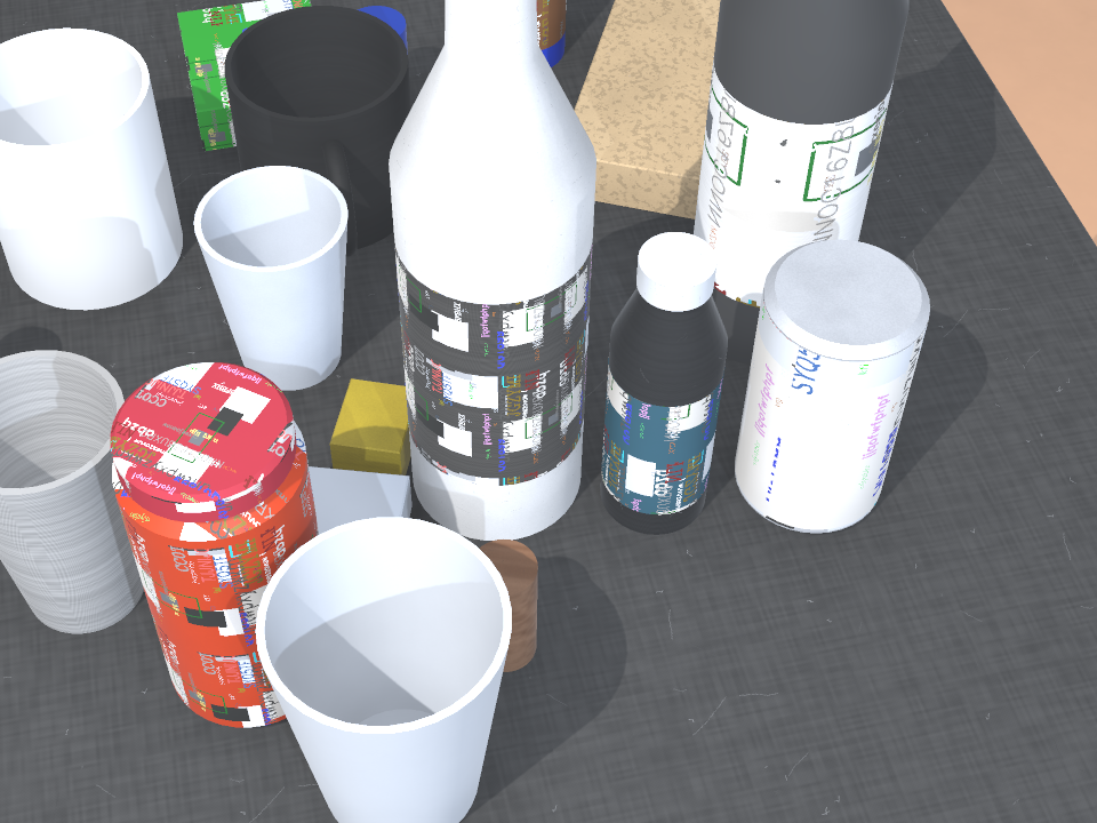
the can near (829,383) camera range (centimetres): 65.6
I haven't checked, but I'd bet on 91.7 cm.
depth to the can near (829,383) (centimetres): 65.6
